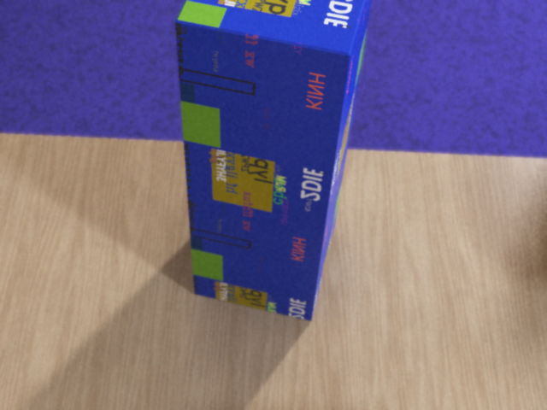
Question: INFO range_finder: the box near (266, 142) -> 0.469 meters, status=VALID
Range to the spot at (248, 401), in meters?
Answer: approx. 0.571 meters

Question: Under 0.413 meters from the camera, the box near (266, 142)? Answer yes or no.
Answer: no

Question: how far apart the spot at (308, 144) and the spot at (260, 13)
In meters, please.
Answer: approx. 0.079 meters

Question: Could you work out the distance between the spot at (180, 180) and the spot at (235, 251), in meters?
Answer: approx. 0.141 meters

